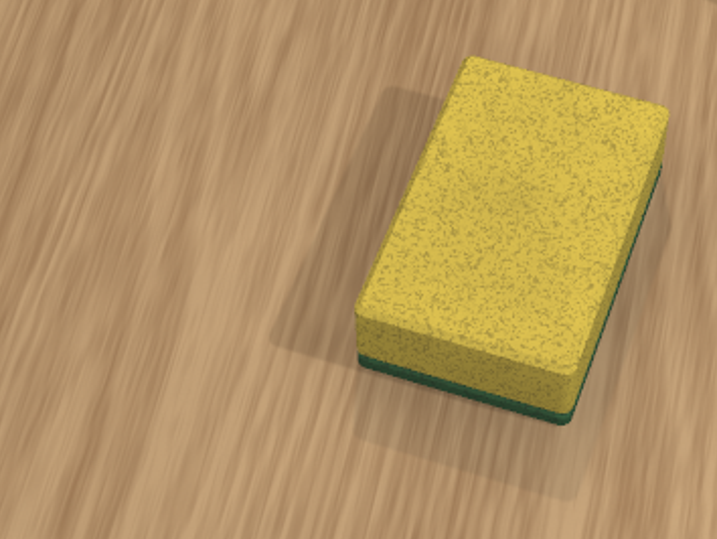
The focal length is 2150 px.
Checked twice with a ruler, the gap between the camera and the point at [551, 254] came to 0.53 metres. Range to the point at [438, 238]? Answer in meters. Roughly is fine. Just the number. 0.53
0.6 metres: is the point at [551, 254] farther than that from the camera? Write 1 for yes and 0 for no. 0
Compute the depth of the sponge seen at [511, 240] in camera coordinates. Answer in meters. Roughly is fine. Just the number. 0.53
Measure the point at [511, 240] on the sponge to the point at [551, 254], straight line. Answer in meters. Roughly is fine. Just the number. 0.01
